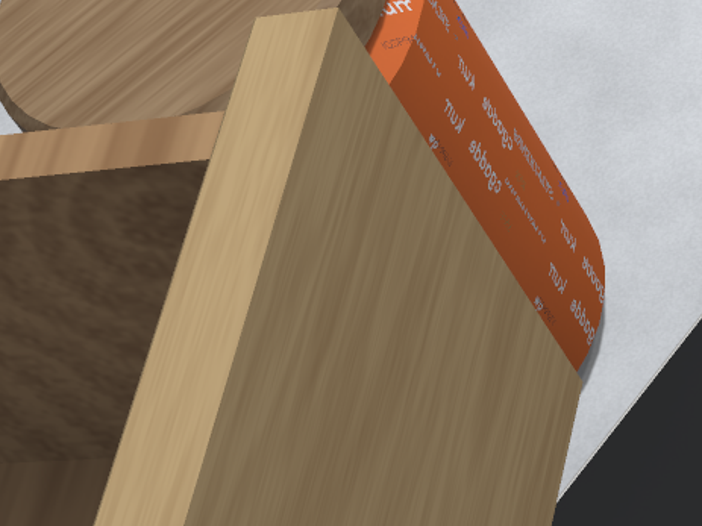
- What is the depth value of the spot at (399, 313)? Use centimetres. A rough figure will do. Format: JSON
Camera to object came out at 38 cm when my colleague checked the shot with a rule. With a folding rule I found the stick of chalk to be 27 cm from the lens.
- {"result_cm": 38}
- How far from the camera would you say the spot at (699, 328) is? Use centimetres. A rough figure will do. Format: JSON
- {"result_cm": 57}
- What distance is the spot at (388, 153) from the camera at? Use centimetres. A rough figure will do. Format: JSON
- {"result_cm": 38}
